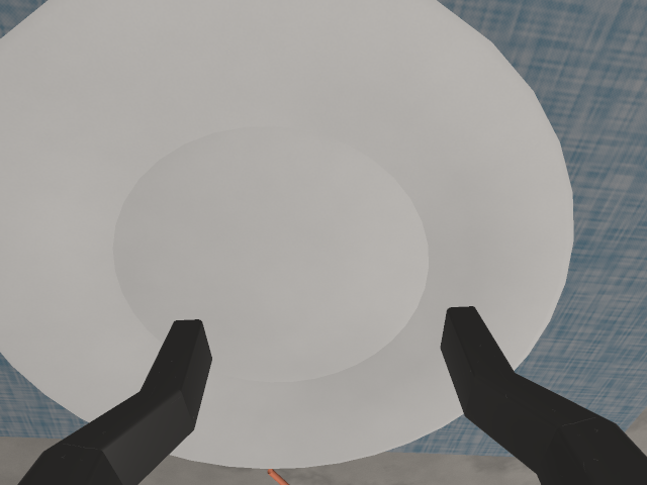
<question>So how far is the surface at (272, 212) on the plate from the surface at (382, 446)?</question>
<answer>I'd say 15.5 cm.</answer>
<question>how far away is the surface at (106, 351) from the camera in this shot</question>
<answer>About 20.3 cm.</answer>
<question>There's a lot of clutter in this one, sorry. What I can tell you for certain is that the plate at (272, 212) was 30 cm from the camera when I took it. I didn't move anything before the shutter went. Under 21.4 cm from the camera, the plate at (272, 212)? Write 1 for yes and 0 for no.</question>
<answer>0</answer>
